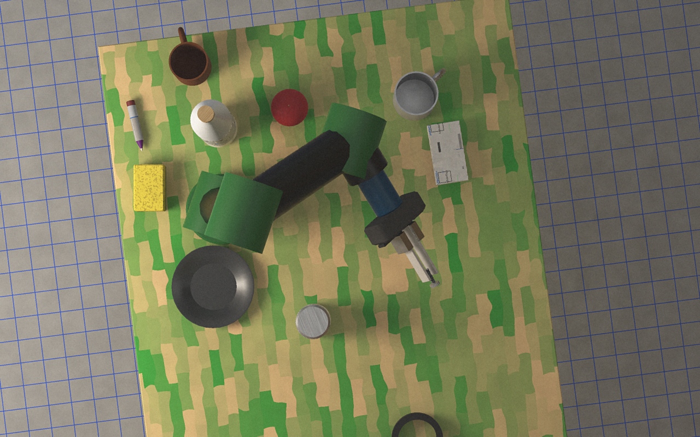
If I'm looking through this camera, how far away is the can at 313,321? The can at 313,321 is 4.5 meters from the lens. 4.5 meters
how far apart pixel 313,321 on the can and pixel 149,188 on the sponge 0.59 meters
